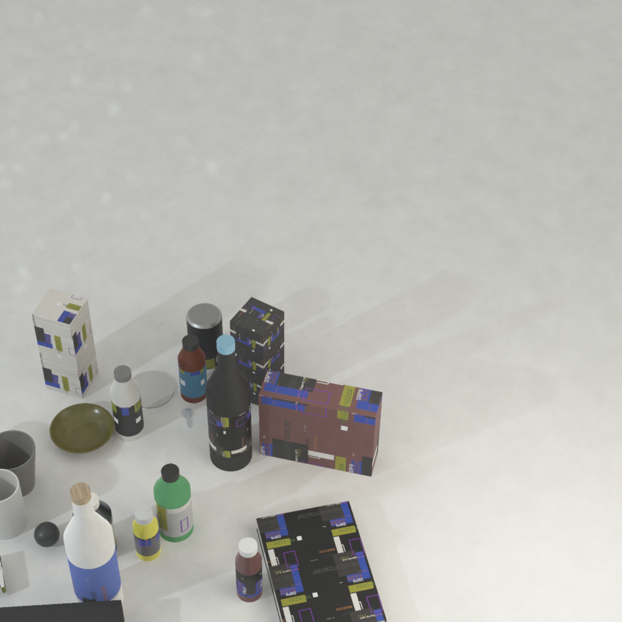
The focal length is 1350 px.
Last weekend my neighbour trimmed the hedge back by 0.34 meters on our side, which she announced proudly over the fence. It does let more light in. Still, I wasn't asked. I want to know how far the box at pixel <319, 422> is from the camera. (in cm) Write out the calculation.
Physical size ≈ 21.1 cm
Endpoints: (259, 411), (379, 434)
Size in pixels = sqrt((379 - 259)^2 + (434 - 411)^2) = 122 px
Depth = focal length * physical size / size in pixels = 1350 * 21.1 / 122 = 233.5 cm
